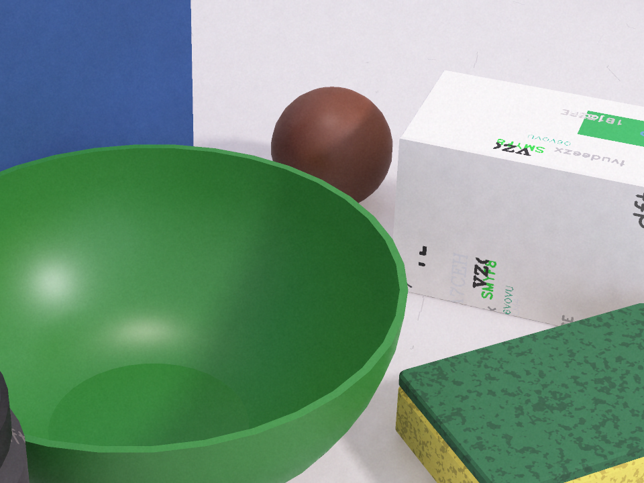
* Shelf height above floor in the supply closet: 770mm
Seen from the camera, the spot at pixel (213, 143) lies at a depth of 784mm.
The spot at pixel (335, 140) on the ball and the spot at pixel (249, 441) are 238mm apart.
